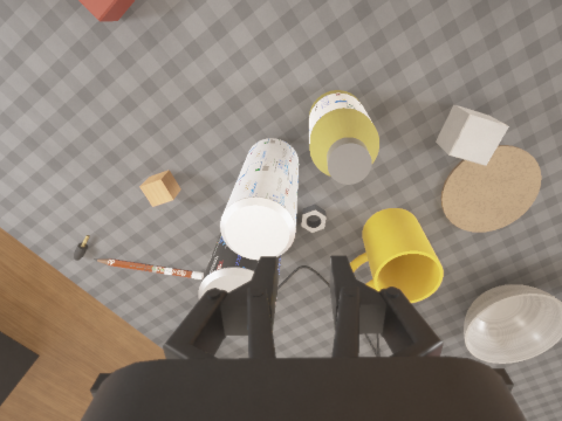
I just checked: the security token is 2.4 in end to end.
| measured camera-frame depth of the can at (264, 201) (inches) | 9.1 |
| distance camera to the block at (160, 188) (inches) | 14 |
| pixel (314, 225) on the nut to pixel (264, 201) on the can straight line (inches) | 6.4 |
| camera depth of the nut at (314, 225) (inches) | 15.2 |
